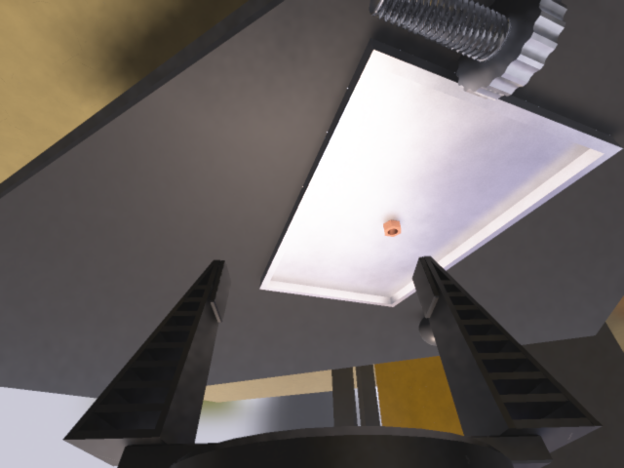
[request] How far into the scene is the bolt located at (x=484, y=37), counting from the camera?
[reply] 11.1 cm.
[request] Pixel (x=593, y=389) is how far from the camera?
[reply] 195.5 cm.
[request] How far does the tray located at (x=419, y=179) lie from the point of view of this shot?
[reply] 20.1 cm.
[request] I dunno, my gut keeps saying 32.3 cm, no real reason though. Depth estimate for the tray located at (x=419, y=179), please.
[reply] 20.1 cm.
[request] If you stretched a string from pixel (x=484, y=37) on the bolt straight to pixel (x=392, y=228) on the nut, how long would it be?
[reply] 14 cm.
